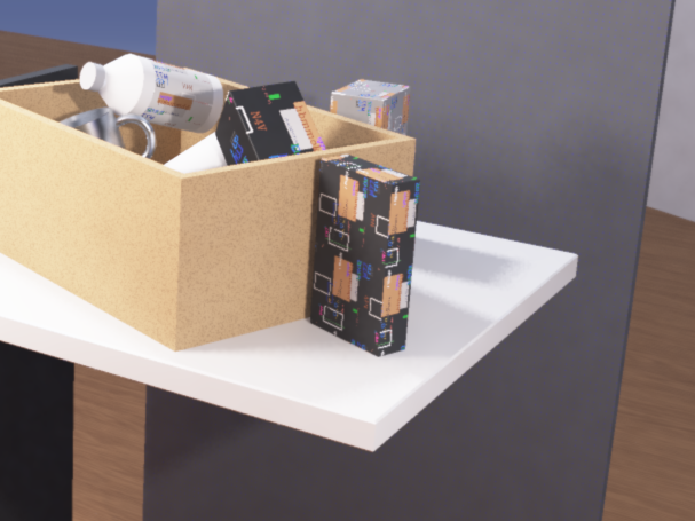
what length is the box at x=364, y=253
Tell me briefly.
Somewhere around 0.18 m.
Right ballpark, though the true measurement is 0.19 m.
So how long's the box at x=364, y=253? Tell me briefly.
Based on your figure, 0.19 m.
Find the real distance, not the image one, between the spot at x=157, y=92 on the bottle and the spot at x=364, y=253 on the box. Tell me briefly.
Straight line: 0.38 m.
